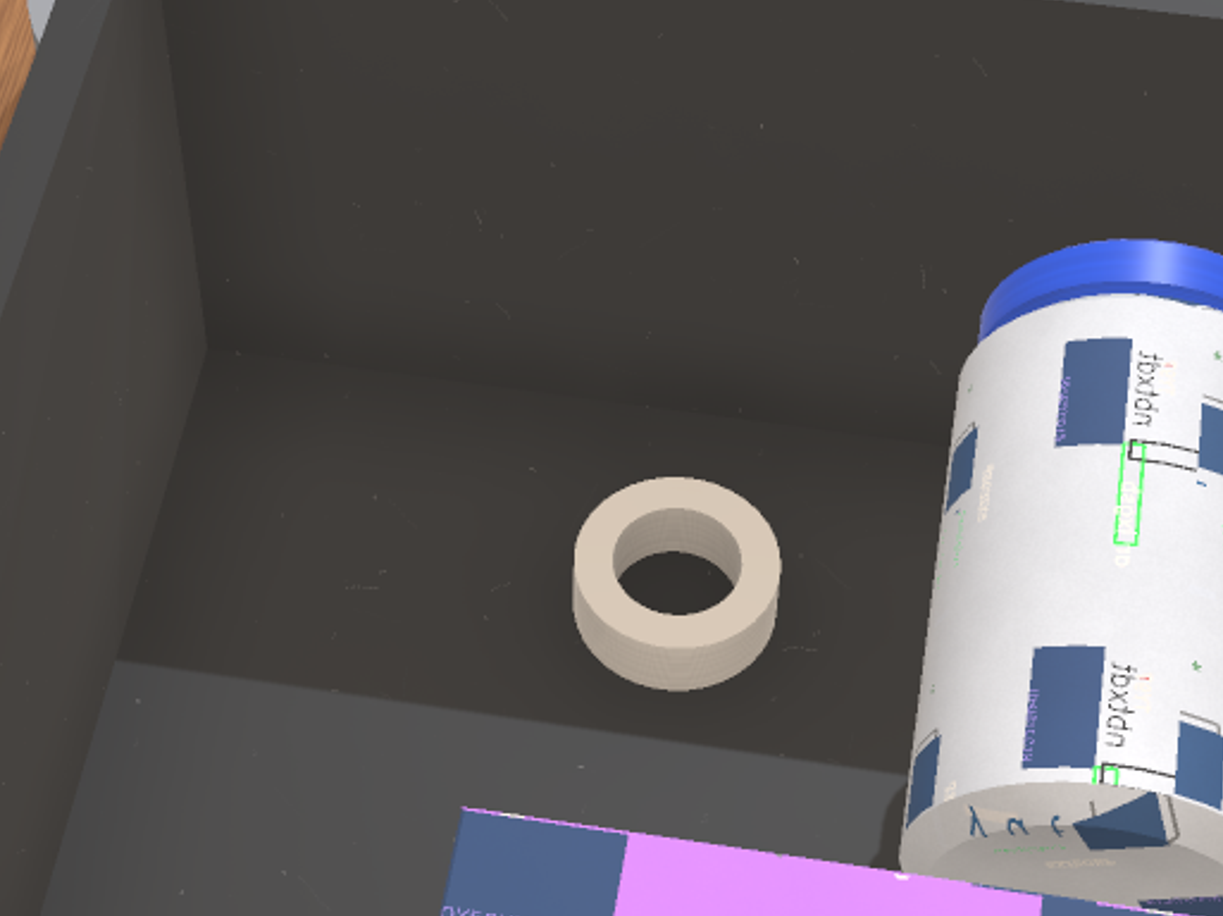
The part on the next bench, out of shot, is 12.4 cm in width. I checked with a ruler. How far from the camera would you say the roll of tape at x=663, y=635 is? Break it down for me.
Actual size ~ 5.0 cm
Endpoints: (575, 583), (778, 583)
Apparent size = 778 - 575 = 203 px
Focal length ~ 3220 px
Depth = focal length * actual size / apparent size = 3220 * 5.0 / 203 = 79.3 cm
